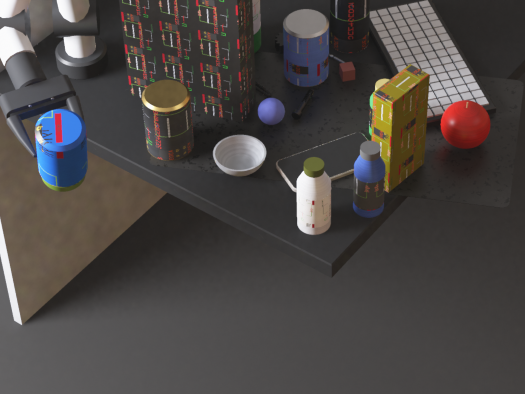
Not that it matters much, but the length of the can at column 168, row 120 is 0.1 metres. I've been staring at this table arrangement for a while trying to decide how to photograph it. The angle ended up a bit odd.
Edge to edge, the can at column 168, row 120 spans 0.06 metres.
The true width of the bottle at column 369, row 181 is 0.04 metres.
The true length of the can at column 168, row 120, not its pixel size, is 0.1 metres.
